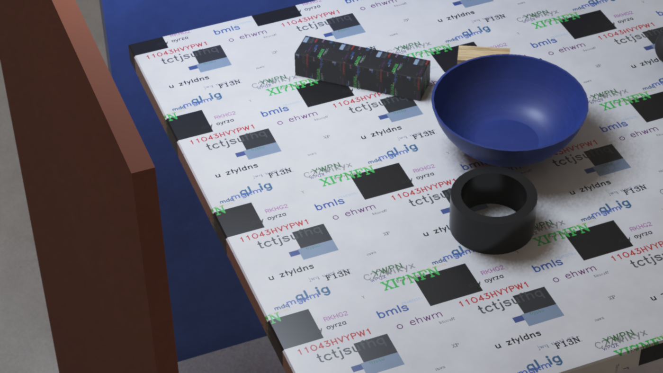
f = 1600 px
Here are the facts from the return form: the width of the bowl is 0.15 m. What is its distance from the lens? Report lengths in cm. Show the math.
True size ≈ 15.0 cm (your figure)
Edge pixels: (433, 110), (587, 110)
Size in the image = 587 - 433 = 154 px
Distance = focal length × true size / size in the image = 1600 × 15.0 / 154 = 155.8 cm
